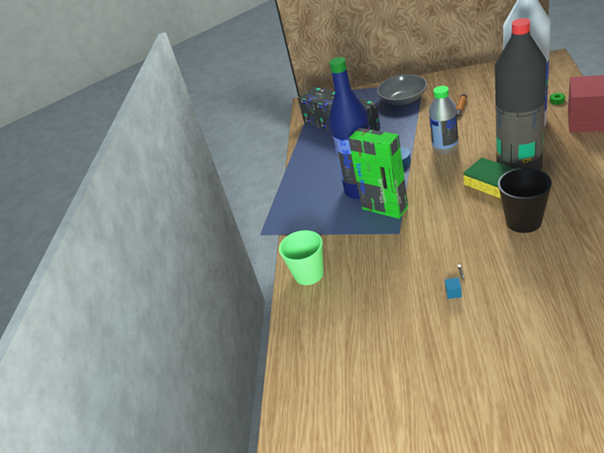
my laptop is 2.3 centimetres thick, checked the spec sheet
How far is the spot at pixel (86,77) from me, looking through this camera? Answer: Estimated at 419.2 centimetres.
